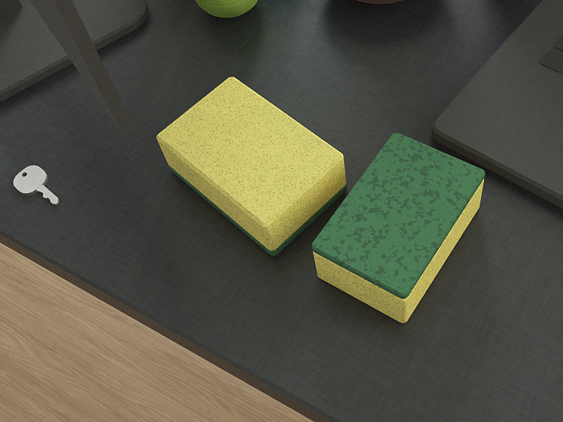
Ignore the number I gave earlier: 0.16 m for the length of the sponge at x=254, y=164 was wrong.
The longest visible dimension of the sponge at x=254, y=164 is 0.12 m.
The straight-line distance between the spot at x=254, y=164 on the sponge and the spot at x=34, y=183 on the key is 0.18 m.
